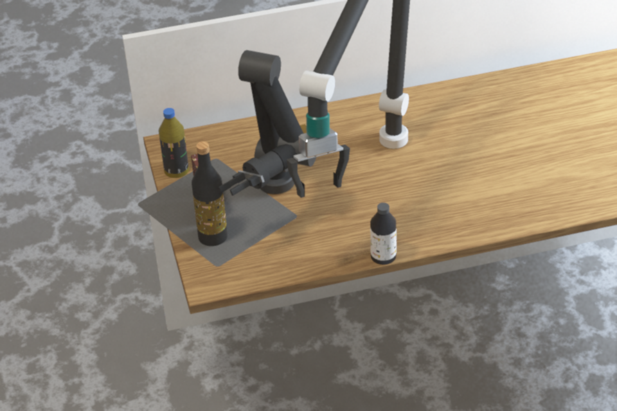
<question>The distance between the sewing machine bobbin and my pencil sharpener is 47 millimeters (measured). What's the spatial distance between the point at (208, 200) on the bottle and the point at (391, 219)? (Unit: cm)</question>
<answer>approx. 45 cm</answer>
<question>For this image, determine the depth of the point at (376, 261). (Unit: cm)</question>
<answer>approx. 348 cm</answer>
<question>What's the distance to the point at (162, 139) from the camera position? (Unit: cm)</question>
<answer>approx. 368 cm</answer>
